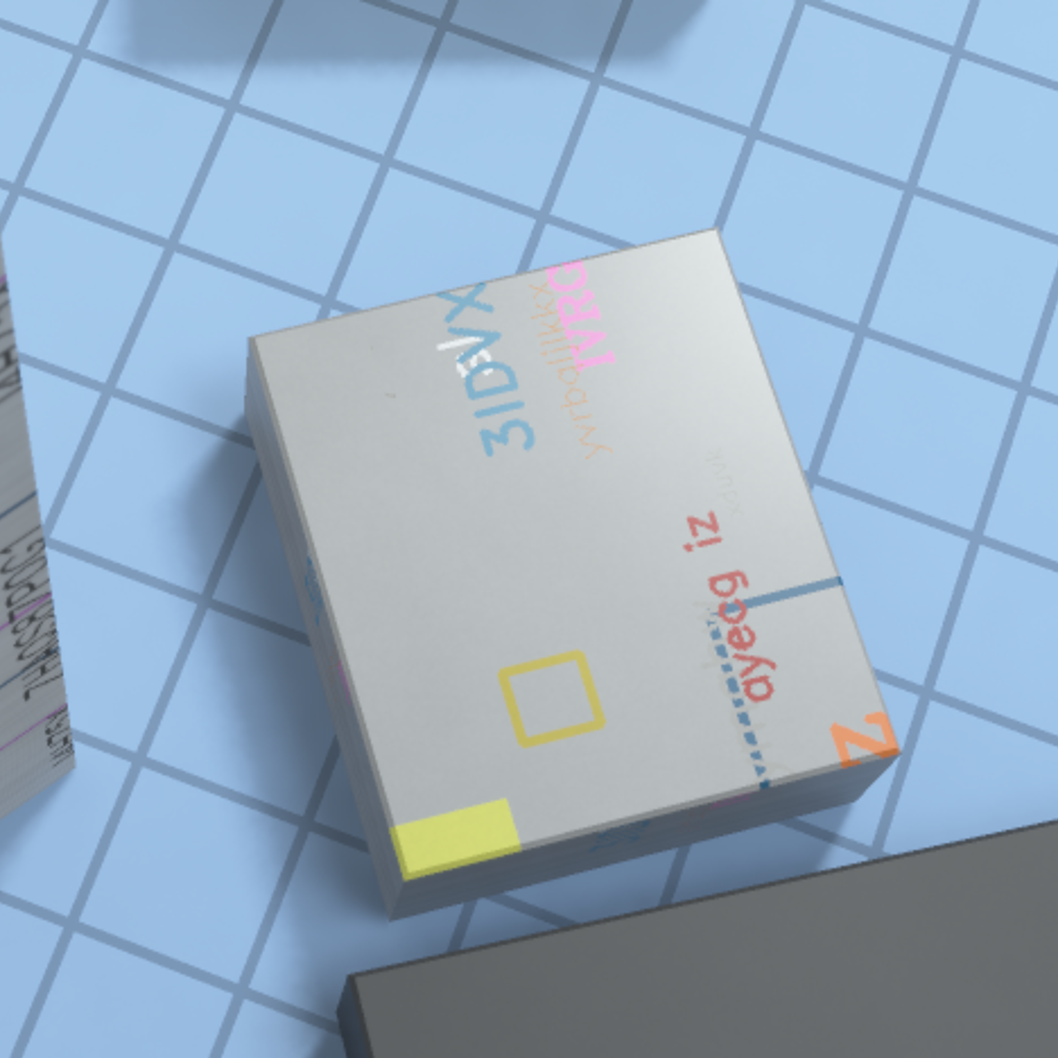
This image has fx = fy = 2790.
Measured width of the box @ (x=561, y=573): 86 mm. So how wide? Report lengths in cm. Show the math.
Physical size = 8.6 cm (as stated)
Answer: 8.6 cm
